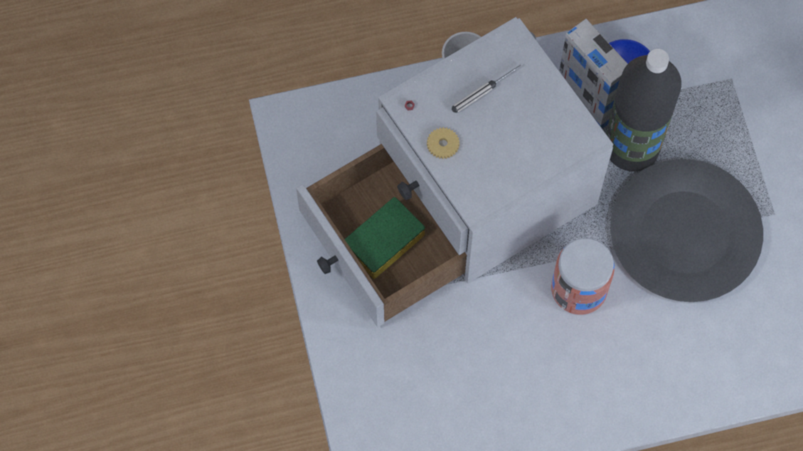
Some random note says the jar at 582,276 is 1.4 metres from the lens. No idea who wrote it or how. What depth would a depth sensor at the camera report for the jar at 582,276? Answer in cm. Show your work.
Physical size ≈ 8.3 cm
Edge pixels: (555, 267), (609, 285)
Size in the image = √((609 − 555)² + (285 − 267)²) = 57 px
Focal length ≈ 1830 px
Distance = focal length × physical size / size in the image = 1830 × 8.3 / 57 = 266.5 cm
